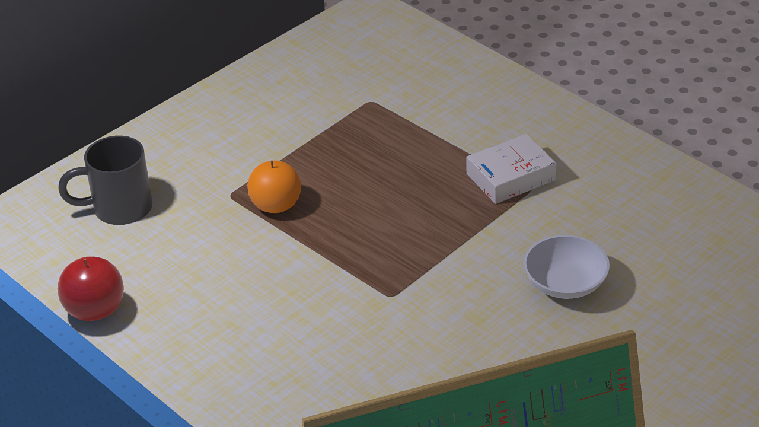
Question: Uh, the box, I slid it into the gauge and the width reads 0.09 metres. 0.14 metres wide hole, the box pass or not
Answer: Yes.

